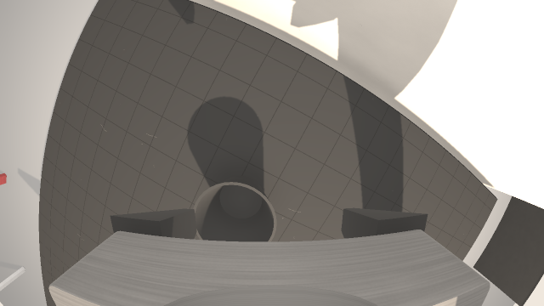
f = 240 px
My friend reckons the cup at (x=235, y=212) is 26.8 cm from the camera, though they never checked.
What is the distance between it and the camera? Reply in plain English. It's roughly 31.6 cm from the lens.
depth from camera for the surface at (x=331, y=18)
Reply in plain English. About 20.6 cm from the camera.
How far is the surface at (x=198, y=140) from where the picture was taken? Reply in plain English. Approximately 30.3 cm.
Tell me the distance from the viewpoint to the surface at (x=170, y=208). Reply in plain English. That's 31.7 cm.
